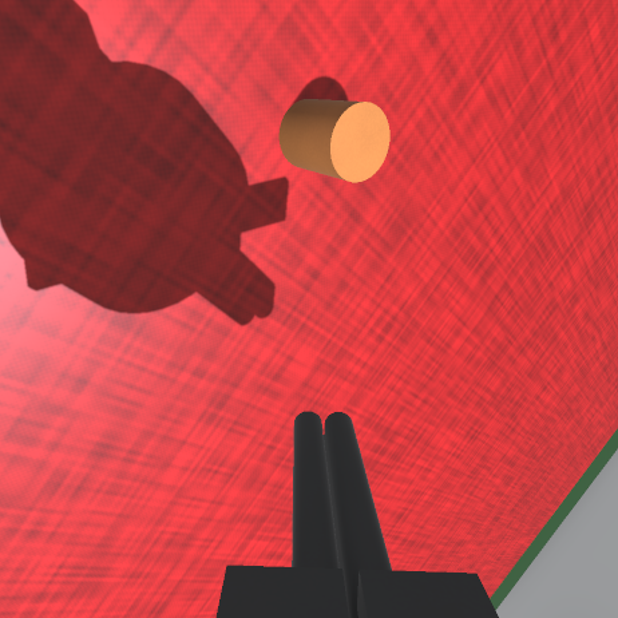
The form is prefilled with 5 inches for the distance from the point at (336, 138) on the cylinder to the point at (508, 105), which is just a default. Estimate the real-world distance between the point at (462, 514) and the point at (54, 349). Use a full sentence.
From the point at (462, 514) to the point at (54, 349) it is 17 inches.
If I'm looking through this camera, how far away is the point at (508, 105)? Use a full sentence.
The point at (508, 105) is at a depth of 10 inches.
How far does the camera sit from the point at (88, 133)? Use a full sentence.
The camera is separated from the point at (88, 133) by 6 inches.
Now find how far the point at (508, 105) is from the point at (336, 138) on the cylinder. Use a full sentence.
The straight-line distance between the point at (336, 138) on the cylinder and the point at (508, 105) is 6 inches.
